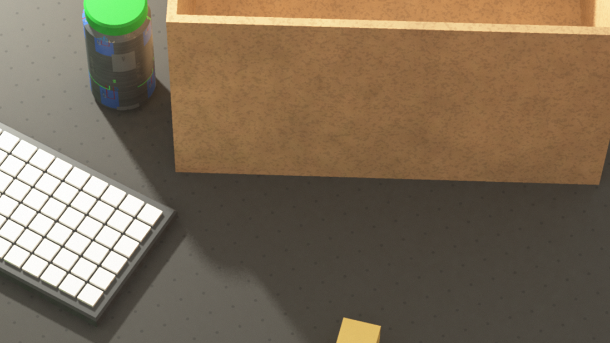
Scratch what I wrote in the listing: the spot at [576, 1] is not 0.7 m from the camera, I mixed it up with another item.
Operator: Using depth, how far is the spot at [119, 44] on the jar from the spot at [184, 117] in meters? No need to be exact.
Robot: Straight line: 0.1 m.
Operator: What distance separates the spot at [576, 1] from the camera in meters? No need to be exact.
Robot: Looks like 2 m.
